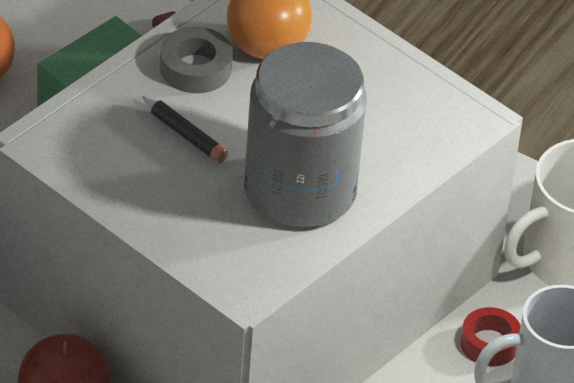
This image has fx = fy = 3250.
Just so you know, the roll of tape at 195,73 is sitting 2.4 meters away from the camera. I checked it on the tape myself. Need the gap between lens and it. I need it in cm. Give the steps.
Distance ≈ 240.0 cm (from the question)
Answer: 240.0 cm
